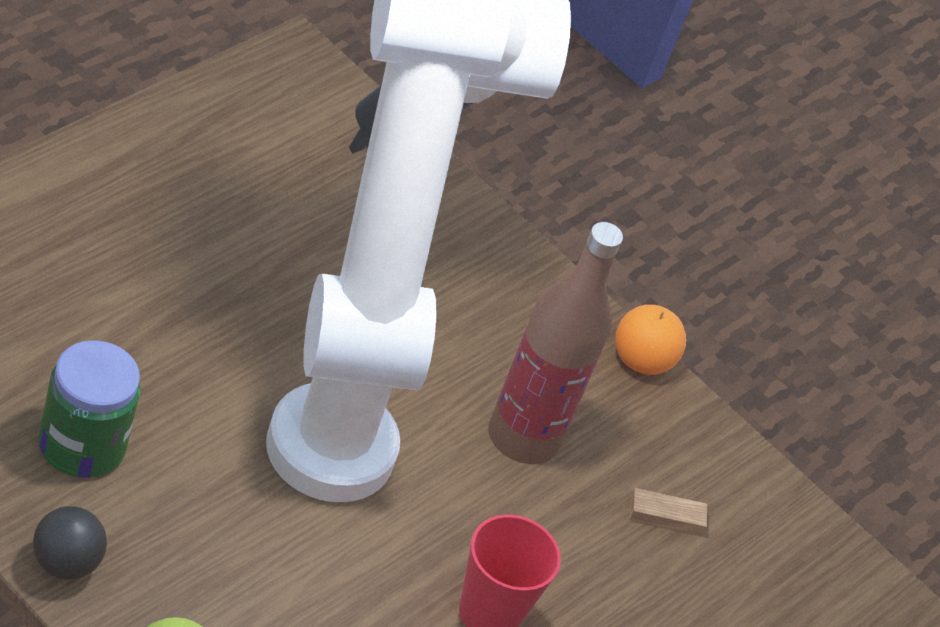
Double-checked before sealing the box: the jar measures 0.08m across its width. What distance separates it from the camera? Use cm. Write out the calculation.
Real size = 8.0 cm (from the question)
Endpoints: (45, 400), (134, 417)
Size in the image = √((134 − 45)² + (417 − 400)²) = 91 px
Focal length ≈ 2710 px
Distance = focal length × real size ÷ size in the image = 2710 × 8.0 ÷ 91 = 238.2 cm
